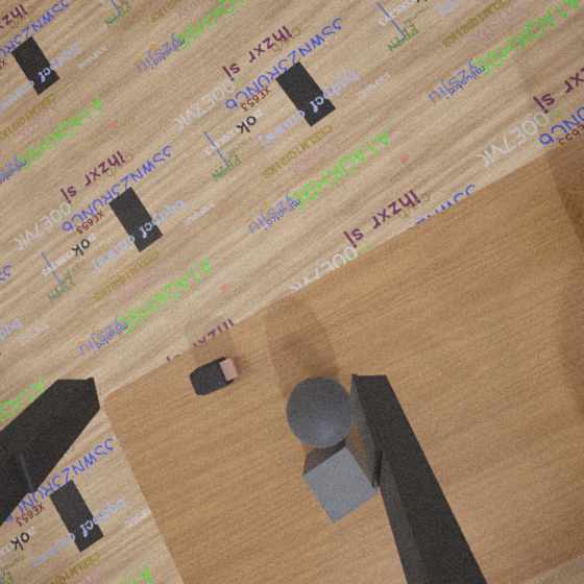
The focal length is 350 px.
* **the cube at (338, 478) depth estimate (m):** 0.21
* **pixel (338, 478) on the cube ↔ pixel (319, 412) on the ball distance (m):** 0.04
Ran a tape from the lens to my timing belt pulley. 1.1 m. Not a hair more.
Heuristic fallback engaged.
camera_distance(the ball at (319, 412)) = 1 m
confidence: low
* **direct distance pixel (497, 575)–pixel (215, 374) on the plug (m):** 0.22
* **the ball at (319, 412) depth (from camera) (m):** 0.2
